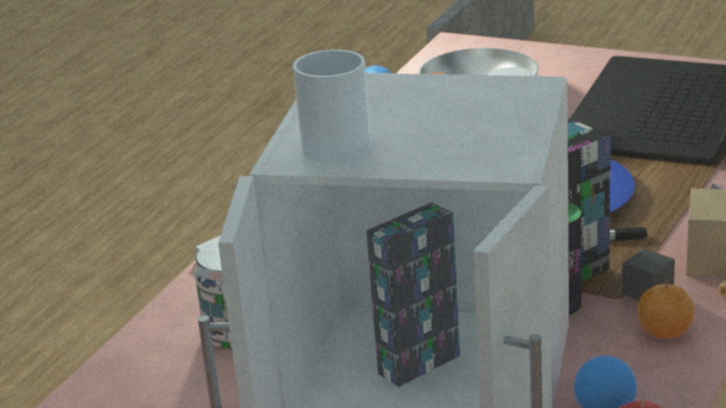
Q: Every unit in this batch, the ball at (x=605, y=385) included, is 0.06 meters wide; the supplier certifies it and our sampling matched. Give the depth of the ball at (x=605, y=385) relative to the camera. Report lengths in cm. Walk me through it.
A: Real span: about 6.0 cm (your figure)
Endpoints: (578, 403), (629, 367)
Span in the image = sqrt((629 - 578)^2 + (403 - 367)^2) = 62 px
Focal length: about 1530 px
Depth = focal length * real span / span in the image = 1530 * 6.0 / 62 = 148.1 cm
